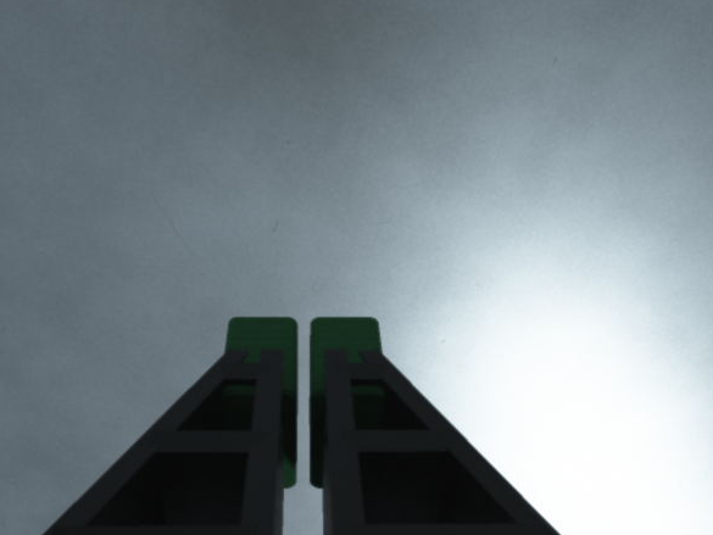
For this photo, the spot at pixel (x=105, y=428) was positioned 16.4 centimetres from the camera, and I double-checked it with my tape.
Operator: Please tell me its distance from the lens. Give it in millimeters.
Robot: 164 mm.
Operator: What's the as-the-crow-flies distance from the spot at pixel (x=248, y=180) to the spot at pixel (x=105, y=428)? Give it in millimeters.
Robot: 68 mm.
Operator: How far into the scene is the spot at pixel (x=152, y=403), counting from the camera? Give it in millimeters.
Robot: 161 mm.
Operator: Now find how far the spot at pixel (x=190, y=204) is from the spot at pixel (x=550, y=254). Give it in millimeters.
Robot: 68 mm.
